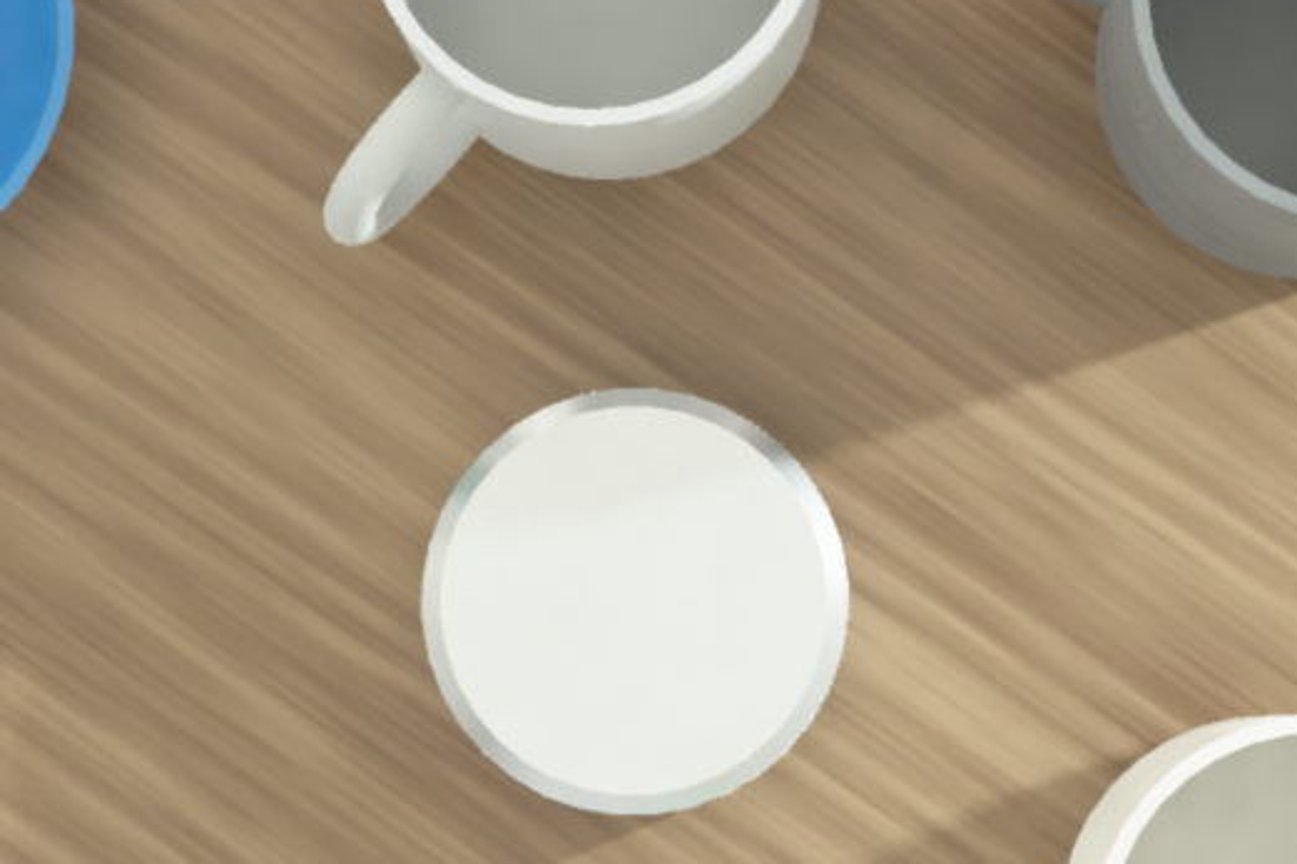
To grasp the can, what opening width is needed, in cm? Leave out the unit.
8.4
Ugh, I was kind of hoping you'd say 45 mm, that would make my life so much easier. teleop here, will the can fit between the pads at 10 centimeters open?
Yes
